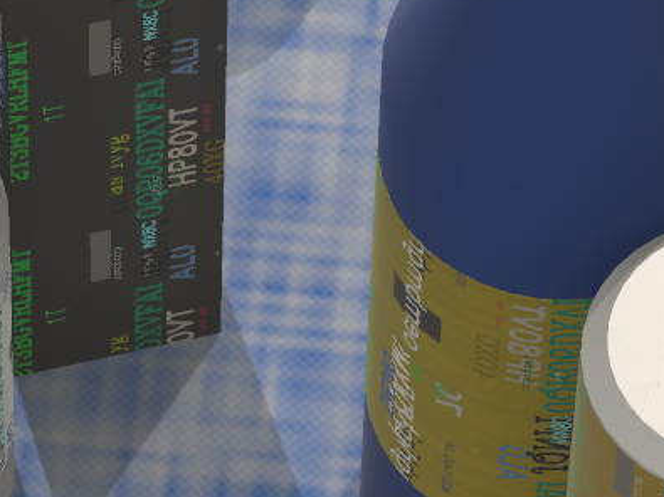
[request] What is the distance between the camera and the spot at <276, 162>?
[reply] The spot at <276, 162> sits 144 cm from the camera.
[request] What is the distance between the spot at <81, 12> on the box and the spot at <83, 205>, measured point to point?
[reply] A string stretched from the spot at <81, 12> on the box to the spot at <83, 205> would measure 6 cm.
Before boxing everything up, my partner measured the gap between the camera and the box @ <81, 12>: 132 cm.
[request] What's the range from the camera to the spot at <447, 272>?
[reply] Relative to the camera, the spot at <447, 272> sits at a depth of 129 cm.
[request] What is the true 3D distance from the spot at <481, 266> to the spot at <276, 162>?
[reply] The vector from the spot at <481, 266> to the spot at <276, 162> has a length of 16 cm.
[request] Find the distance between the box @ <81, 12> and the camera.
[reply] The range from the camera to the box @ <81, 12> is 132 cm.
